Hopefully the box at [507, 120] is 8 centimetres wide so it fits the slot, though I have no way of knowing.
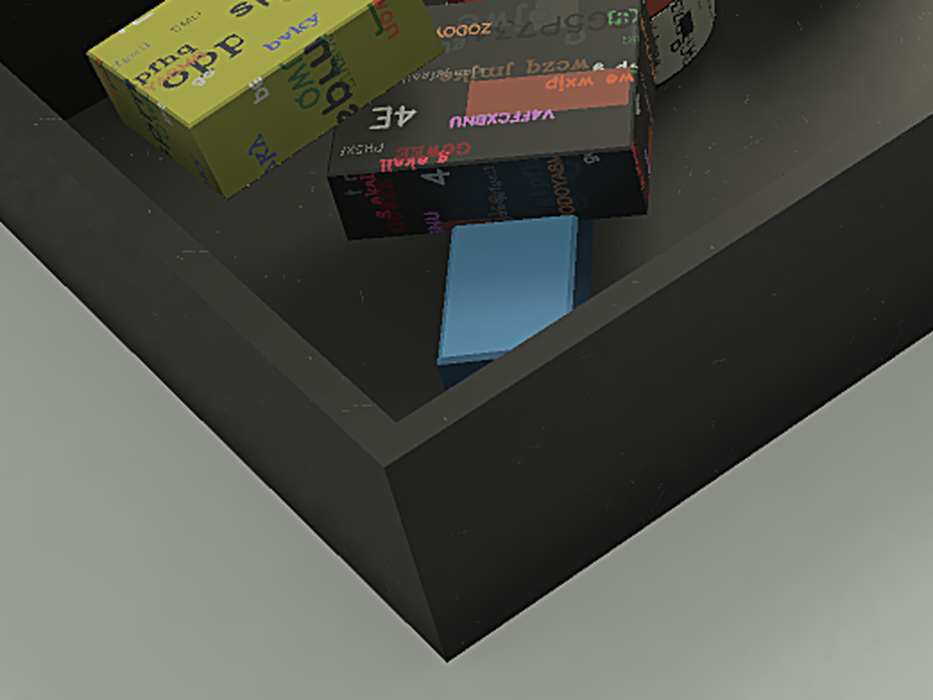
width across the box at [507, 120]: 9.5 centimetres
